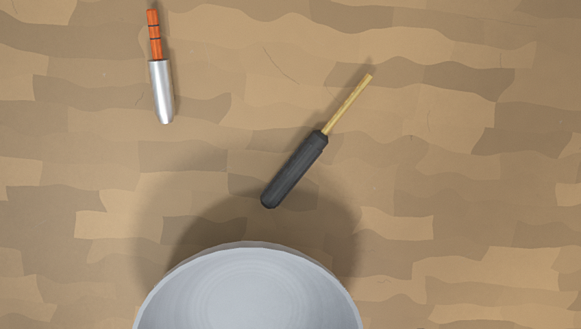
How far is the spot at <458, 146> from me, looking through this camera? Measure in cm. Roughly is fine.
approx. 36cm
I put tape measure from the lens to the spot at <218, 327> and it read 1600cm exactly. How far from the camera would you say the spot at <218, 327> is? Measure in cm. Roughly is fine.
About 39cm, going by the photo. Is 1600cm a typo?
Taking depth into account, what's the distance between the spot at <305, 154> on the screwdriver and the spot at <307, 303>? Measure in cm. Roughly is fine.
approx. 12cm
